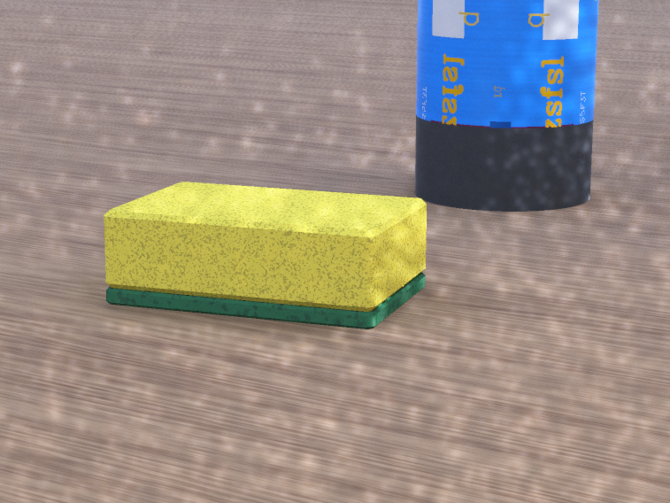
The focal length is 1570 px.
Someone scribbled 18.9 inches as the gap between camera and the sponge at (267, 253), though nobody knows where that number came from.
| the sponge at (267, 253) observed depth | 21.6 inches |
